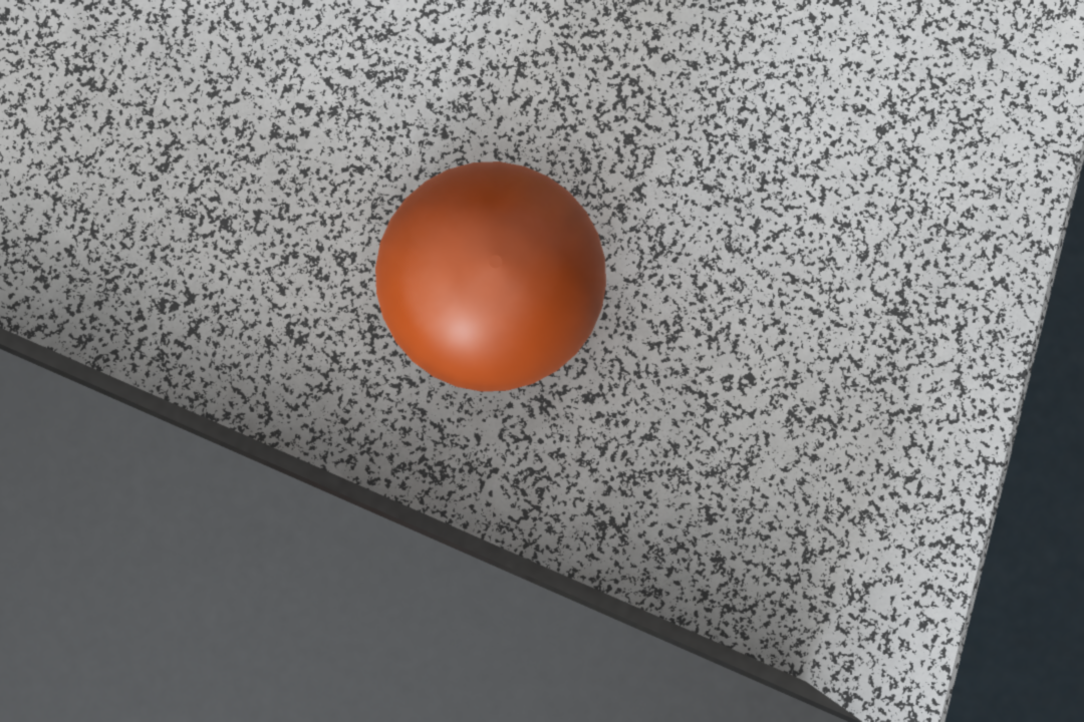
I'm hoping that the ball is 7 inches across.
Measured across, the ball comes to 1.7 inches.
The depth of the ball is 8.3 inches.
